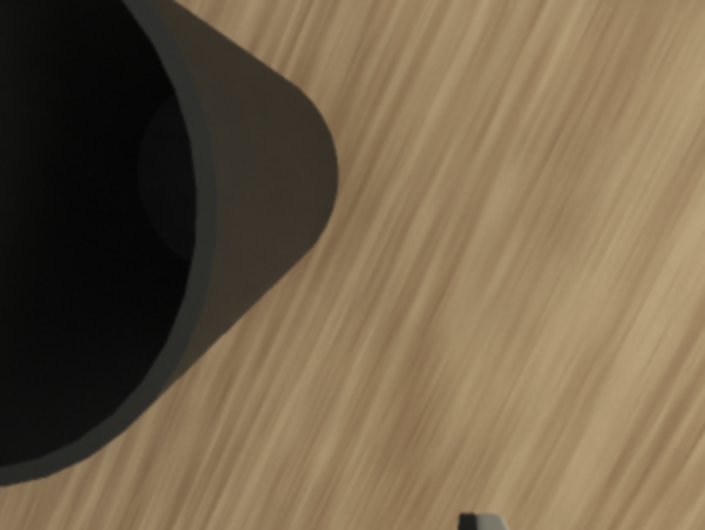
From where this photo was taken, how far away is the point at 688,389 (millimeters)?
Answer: 205 mm
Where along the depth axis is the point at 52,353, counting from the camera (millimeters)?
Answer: 166 mm
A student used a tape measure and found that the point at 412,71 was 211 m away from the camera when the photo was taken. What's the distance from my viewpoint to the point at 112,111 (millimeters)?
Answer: 209 mm
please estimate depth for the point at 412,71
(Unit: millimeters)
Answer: About 211 mm, going by the photo. Is 211 m a typo?
